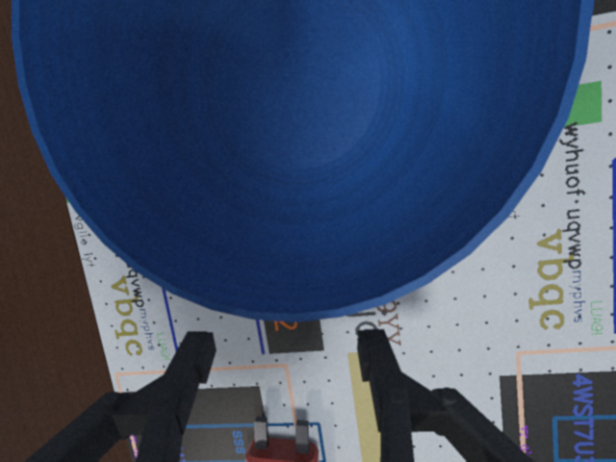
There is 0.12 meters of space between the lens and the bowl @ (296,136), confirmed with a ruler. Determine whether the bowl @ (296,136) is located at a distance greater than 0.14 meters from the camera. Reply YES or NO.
NO

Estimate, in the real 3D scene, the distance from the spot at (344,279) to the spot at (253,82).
0.07 meters

